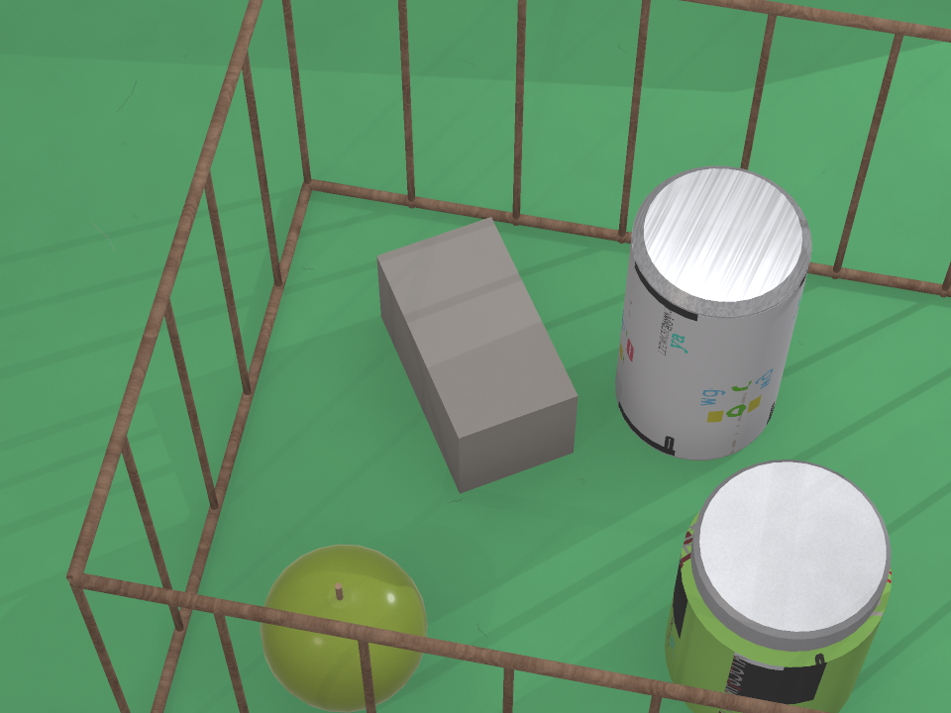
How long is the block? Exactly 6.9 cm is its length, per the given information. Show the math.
True span ≈ 6.9 cm (your figure)
There's nothing to calculate: the length is 6.9 cm.
